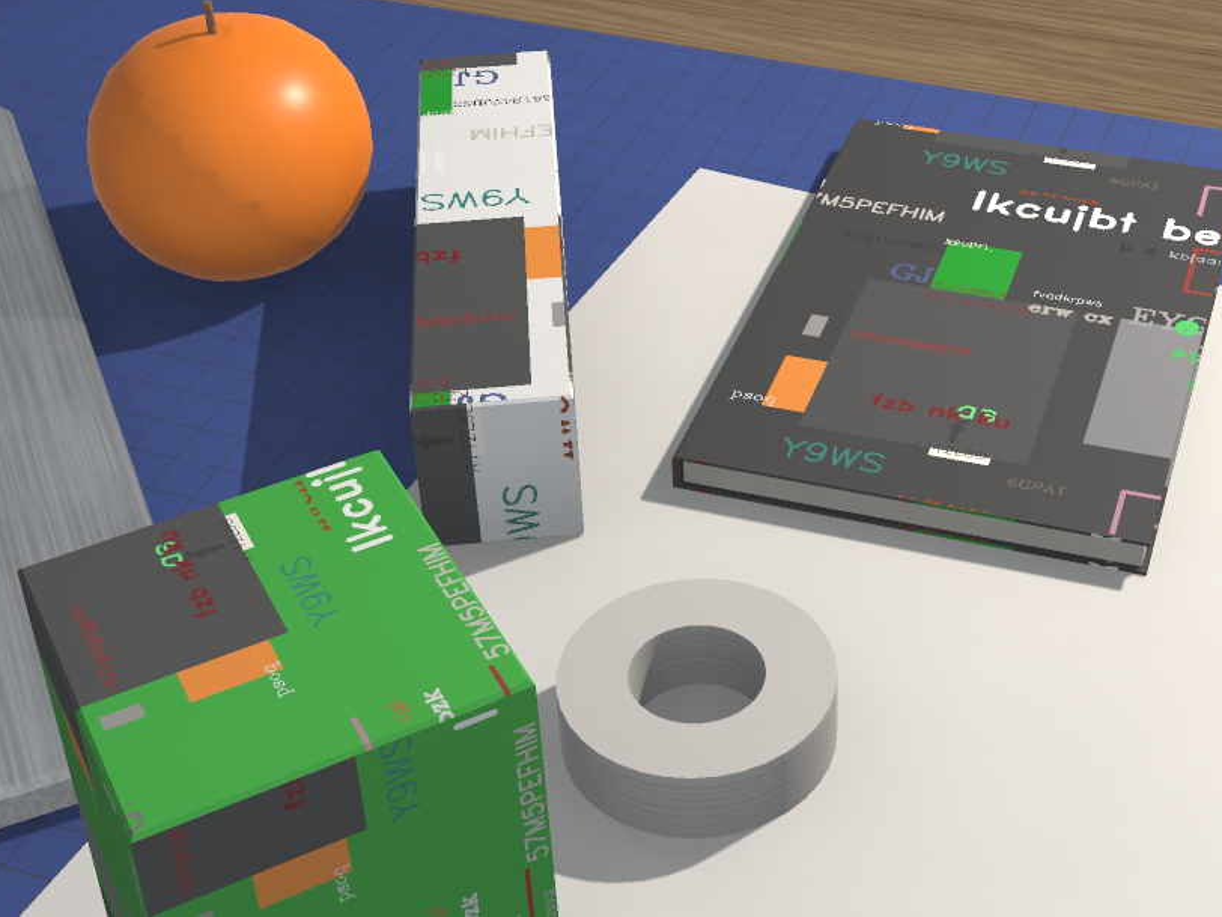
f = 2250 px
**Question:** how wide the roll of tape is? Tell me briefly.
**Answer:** My estimate is 6.3 cm.

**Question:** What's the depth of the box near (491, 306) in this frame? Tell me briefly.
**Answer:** 59.5 cm.

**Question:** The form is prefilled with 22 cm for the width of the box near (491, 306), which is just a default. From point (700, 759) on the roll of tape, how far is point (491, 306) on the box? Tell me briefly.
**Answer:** Looks like 15.2 cm.

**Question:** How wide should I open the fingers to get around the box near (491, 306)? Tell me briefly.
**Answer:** The box near (491, 306): about 4.1 cm.

